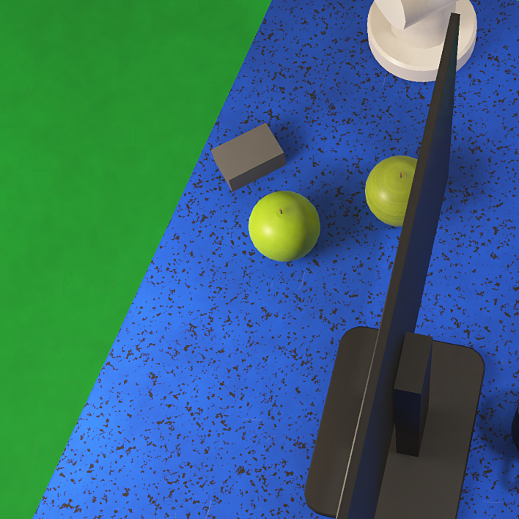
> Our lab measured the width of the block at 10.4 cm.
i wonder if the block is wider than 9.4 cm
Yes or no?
Yes.
